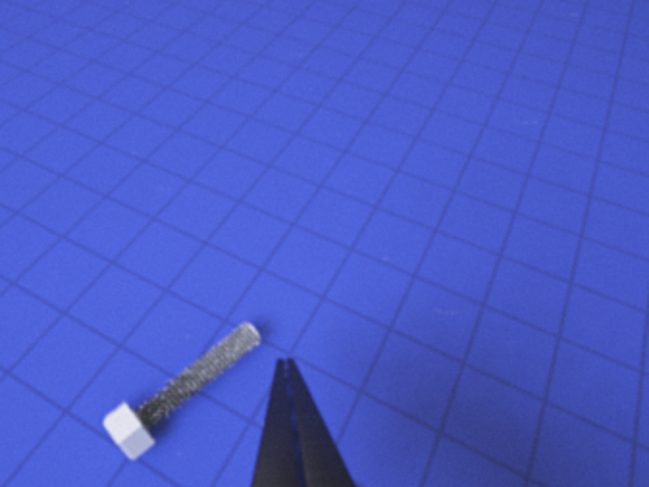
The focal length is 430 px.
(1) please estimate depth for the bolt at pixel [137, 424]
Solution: 14.6 cm
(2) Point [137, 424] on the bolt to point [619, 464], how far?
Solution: 18.9 cm
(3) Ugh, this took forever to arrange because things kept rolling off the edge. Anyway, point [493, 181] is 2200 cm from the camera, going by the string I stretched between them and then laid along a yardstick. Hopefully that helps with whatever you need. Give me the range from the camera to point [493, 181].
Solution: It looks closer to 27.8 cm, so I'd double-check that 2200 cm.
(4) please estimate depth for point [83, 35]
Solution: 34.4 cm
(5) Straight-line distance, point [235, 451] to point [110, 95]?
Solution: 26.1 cm
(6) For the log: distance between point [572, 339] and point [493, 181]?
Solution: 10.4 cm
